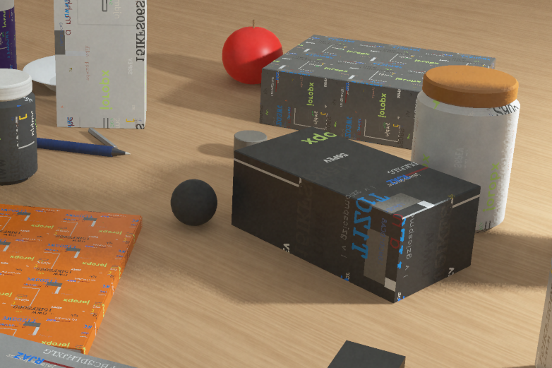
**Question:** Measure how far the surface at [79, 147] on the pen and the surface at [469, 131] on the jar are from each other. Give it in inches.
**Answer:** 15.1in

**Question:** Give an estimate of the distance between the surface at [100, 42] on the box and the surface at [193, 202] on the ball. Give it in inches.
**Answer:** 11in

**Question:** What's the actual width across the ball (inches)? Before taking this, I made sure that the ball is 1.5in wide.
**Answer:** 1.5in

